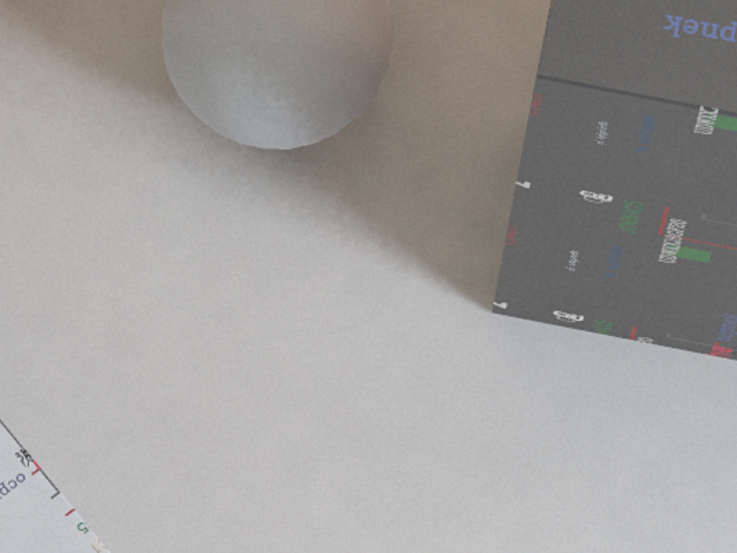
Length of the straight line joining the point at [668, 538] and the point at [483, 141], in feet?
0.4
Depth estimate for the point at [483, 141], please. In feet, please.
5.8
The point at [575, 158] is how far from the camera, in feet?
5.3
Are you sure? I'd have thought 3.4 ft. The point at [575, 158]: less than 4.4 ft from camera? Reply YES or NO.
NO.
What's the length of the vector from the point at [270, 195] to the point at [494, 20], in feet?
0.3
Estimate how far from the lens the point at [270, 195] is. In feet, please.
5.8
